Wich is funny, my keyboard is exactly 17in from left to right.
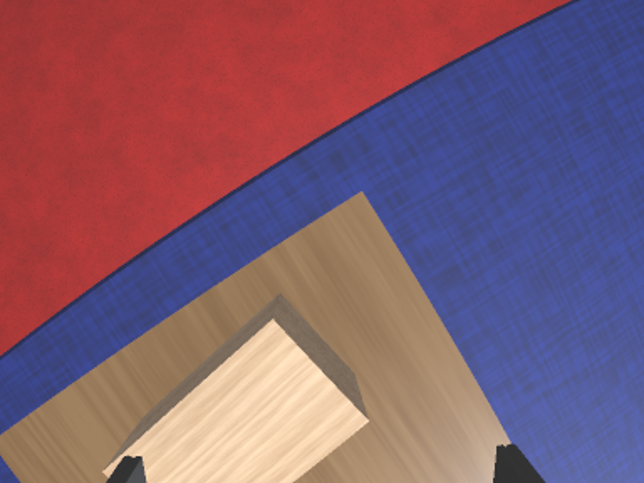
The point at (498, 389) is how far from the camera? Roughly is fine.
9in
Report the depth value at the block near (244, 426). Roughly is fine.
6in
